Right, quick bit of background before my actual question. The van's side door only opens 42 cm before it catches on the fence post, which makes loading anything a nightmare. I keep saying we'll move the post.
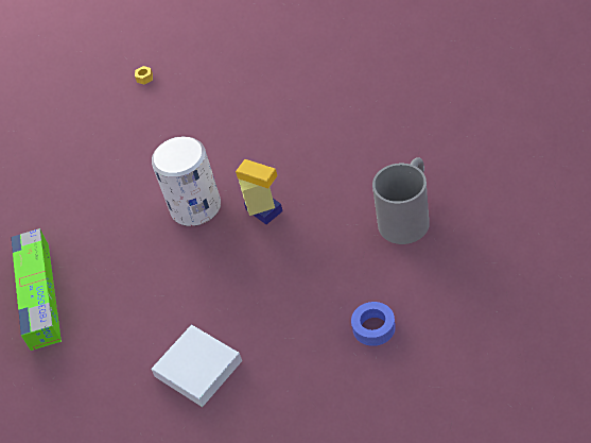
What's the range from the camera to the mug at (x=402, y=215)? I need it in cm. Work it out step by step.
Physical span ≈ 10.6 cm
Endpoints: (396, 163), (407, 243)
Span in the image = √((407 - 396)² + (243 - 163)²) = 81 px
Focal length ≈ 1030 px
Depth = focal length × physical span / span in the image = 1030 × 10.6 / 81 = 134.8 cm
